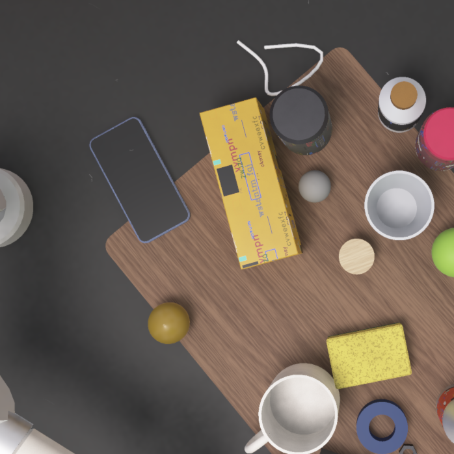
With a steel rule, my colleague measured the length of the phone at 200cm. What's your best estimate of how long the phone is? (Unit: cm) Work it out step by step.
200cm can't be right, so I'll go by the picture.
Depth ≈ 102.8 cm
Edges: (111, 127), (167, 232)
Apparent size = √((167 − 111)² + (232 − 127)²) = 119 px
Focal length ≈ 820 px
Actual size = depth × apparent size ÷ focal length = 102.8 × 119 ÷ 820 = 14.9 cm
